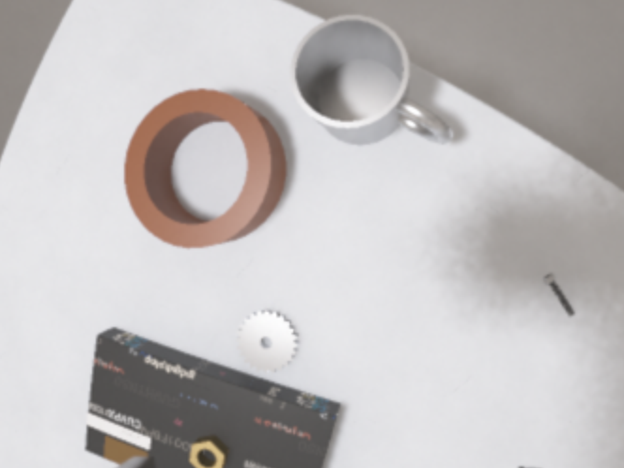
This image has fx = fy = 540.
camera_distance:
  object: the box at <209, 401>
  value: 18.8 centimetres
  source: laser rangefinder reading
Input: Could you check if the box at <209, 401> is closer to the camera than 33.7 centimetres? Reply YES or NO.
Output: YES
